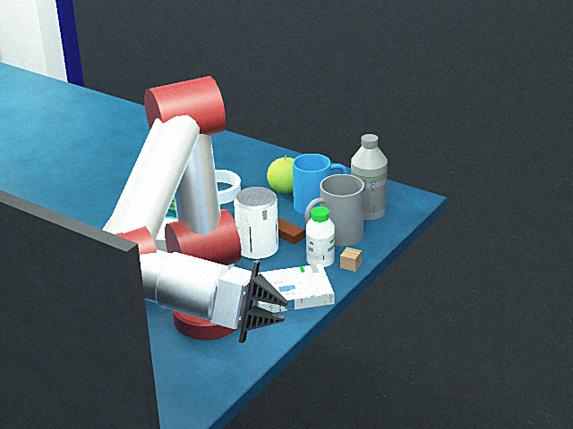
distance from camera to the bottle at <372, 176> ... 1.89 m.
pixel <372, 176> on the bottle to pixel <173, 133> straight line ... 0.53 m.
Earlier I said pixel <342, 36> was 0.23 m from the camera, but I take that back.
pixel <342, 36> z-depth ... 4.99 m.
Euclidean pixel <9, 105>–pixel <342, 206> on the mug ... 0.95 m.
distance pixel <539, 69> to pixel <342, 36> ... 0.95 m.
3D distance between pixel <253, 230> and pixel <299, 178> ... 0.17 m.
